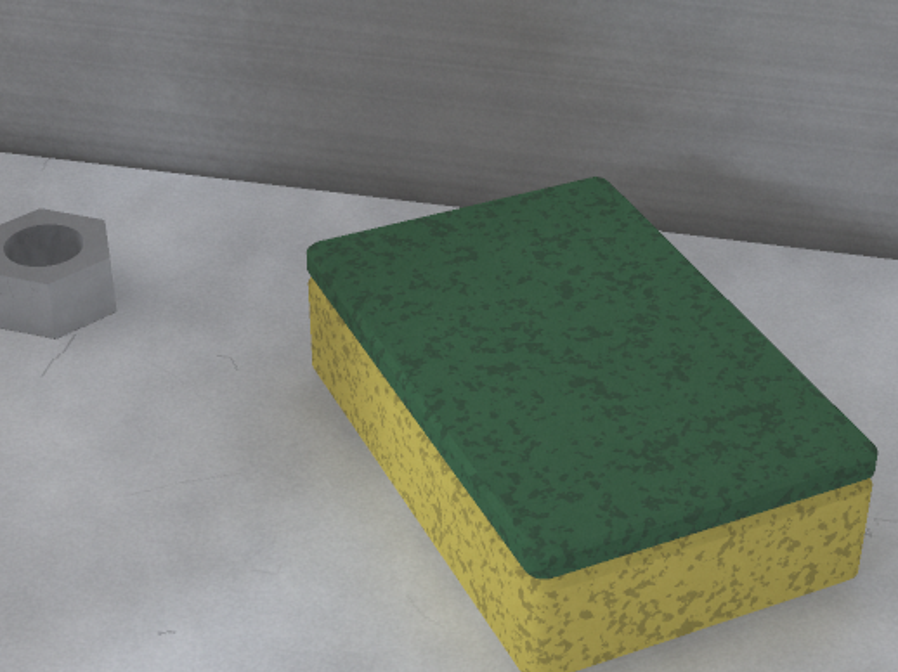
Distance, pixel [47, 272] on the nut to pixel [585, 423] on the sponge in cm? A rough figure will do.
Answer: 13
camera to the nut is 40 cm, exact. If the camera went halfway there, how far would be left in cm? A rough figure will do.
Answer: 20
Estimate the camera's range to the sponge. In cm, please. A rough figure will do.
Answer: 34
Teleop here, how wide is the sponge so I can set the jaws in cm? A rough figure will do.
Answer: 7
